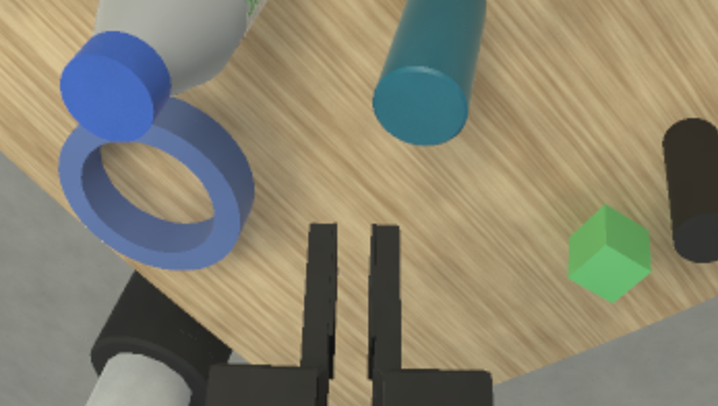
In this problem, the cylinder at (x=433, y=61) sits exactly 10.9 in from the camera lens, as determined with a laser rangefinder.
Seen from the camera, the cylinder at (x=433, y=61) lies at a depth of 10.9 in.
